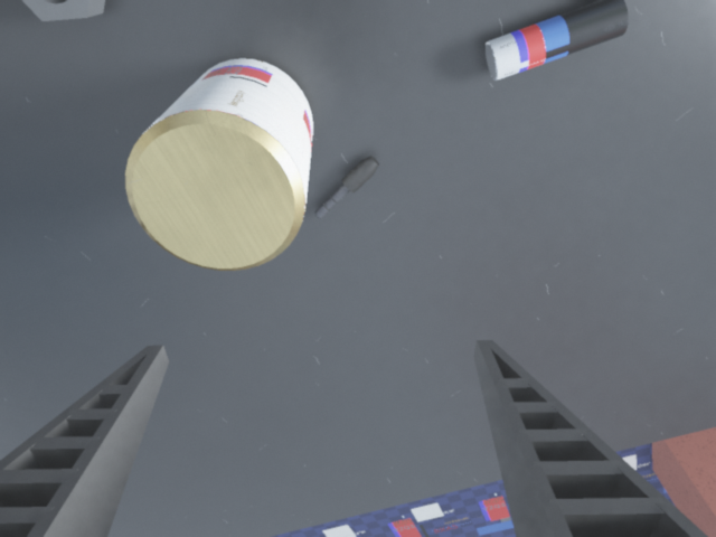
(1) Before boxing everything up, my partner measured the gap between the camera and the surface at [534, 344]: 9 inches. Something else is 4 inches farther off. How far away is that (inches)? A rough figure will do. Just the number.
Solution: 13
